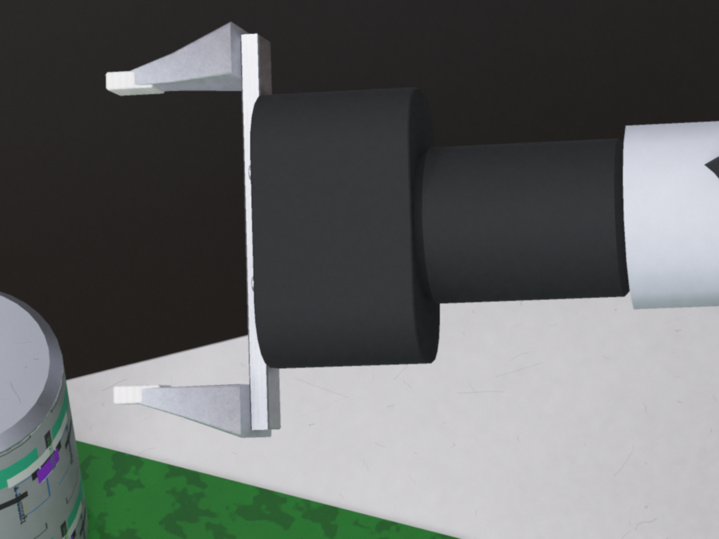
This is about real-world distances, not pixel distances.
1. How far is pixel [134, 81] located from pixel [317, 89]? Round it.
Around 0.48 m
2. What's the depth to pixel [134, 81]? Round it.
Around 0.83 m
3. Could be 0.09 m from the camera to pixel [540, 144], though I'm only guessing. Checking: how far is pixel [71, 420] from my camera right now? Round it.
Around 0.92 m
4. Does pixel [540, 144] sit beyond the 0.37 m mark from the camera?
Yes
